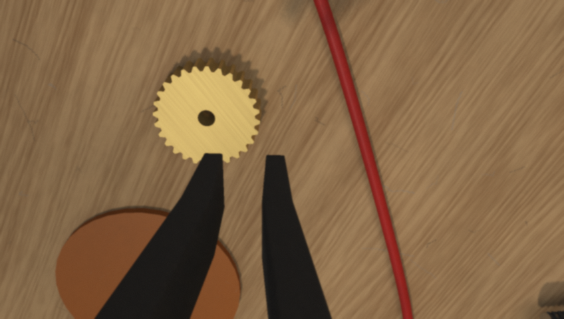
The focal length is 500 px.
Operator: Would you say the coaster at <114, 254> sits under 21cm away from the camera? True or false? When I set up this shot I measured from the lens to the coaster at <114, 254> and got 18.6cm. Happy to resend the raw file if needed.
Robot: true
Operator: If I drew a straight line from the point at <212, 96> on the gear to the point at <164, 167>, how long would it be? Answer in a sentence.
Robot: It comes to 3.7cm.
